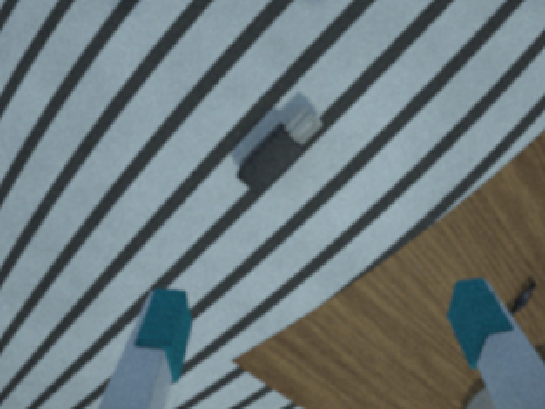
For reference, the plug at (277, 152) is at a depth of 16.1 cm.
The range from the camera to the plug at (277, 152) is 16.1 cm.
